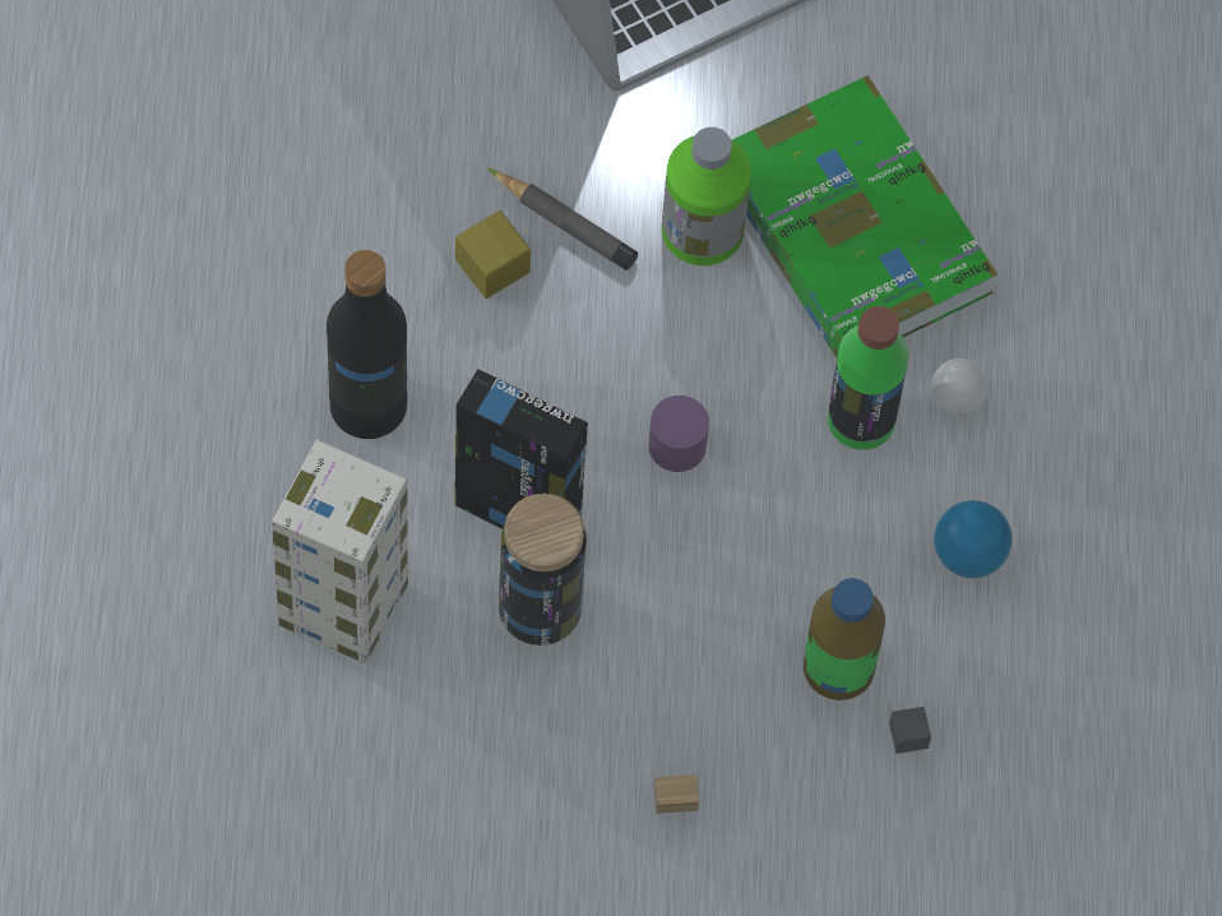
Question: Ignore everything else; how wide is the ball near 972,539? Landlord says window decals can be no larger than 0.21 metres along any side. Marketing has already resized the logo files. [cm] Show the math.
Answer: Distance from the camera ~ 375.1 cm
Endpoints: (945, 566), (1000, 511)
Size in pixels = sqrt((1000 - 945)**2 + (566 - 511)**2) = 78 px
Focal length ~ 4950 px
Actual size = distance from the camera * size in pixels / focal length = 375.1 * 78 / 4950 = 5.9 cm
